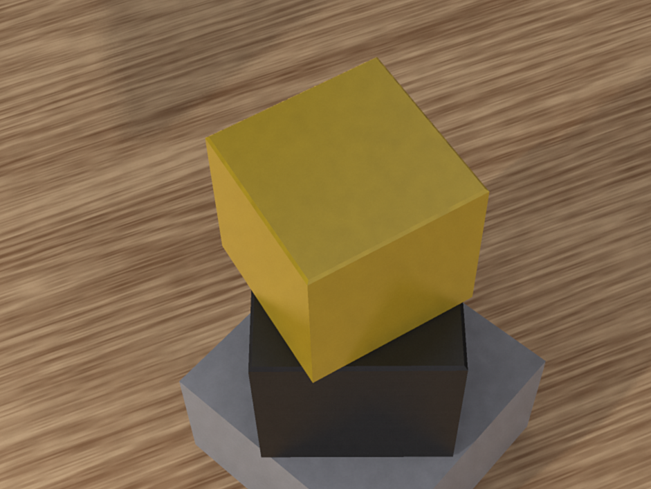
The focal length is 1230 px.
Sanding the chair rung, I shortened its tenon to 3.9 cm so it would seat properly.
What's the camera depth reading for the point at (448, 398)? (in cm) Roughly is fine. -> The z-distance from the camera to the point at (448, 398) is 25 cm.
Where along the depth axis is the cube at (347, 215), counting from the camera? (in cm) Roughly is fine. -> The depth at the cube at (347, 215) is 21 cm.
